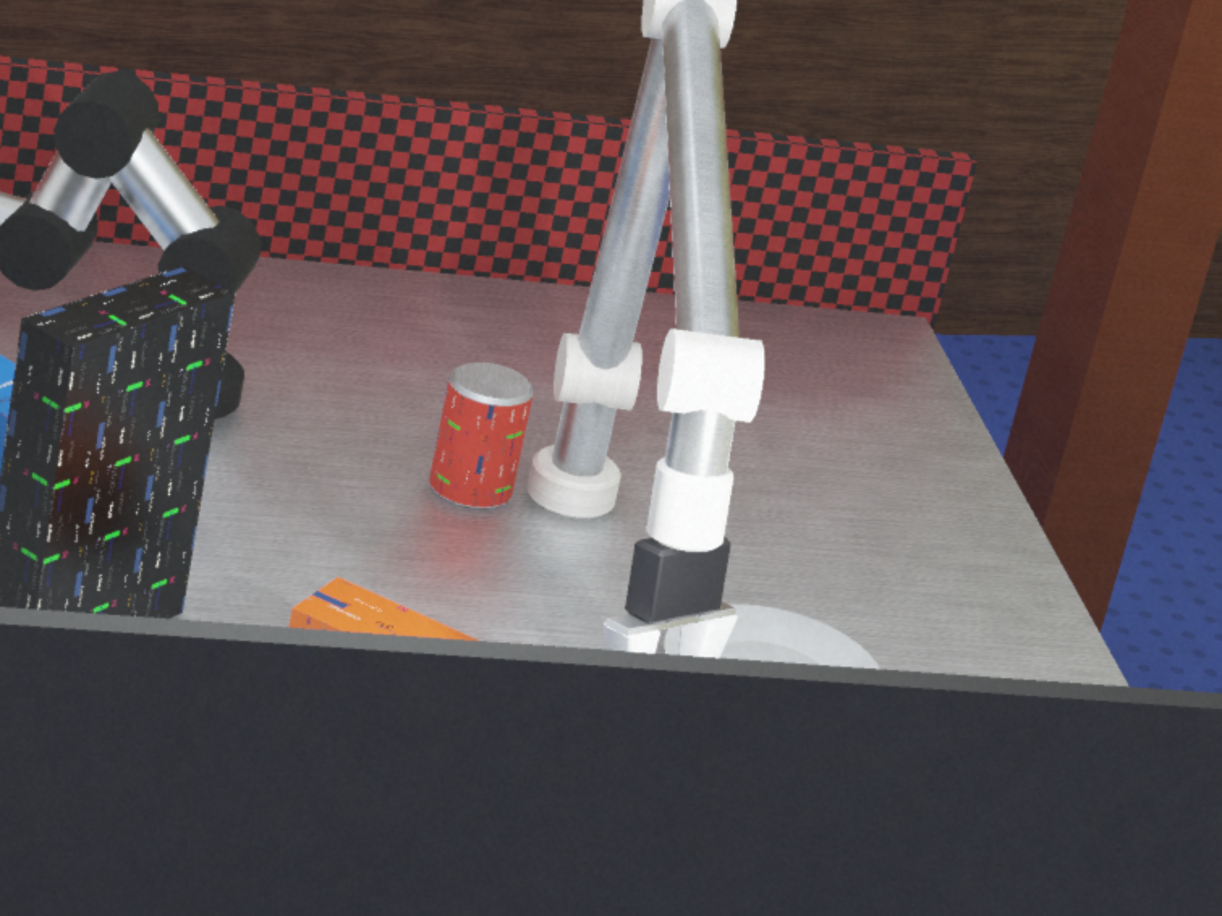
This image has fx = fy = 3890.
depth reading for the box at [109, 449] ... 297 cm
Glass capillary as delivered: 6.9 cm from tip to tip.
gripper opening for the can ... 7 cm
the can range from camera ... 334 cm
